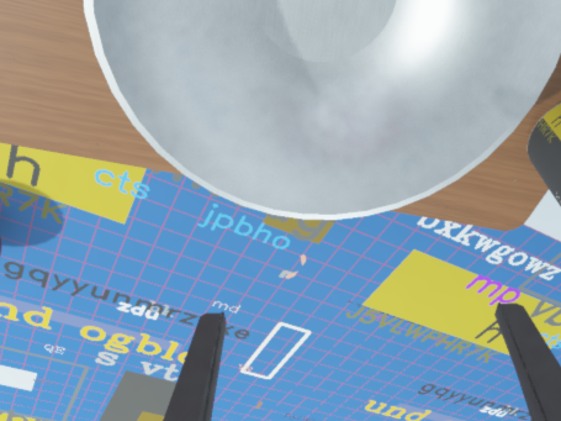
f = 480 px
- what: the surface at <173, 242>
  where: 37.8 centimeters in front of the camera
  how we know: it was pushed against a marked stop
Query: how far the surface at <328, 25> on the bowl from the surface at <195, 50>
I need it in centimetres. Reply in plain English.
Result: The distance from the surface at <328, 25> on the bowl to the surface at <195, 50> is 7.3 centimeters.
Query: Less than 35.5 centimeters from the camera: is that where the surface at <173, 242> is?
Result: no
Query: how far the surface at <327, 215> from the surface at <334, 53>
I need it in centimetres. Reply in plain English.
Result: The surface at <327, 215> and the surface at <334, 53> are 9.3 centimeters apart.
